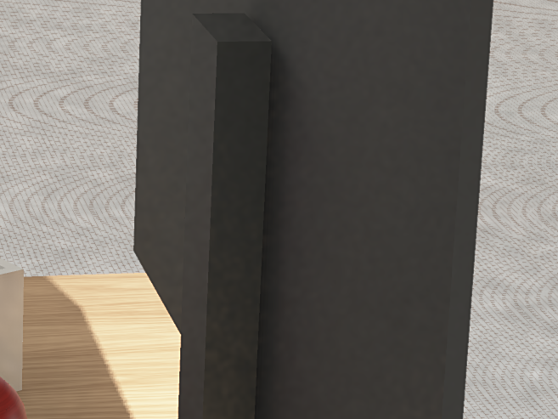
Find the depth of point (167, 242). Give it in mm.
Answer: about 1328 millimeters
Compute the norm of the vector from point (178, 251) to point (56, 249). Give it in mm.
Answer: about 2467 millimeters
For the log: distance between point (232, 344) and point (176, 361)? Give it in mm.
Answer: about 351 millimeters
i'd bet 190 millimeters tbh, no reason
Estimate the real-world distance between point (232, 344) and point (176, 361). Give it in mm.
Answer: about 351 millimeters
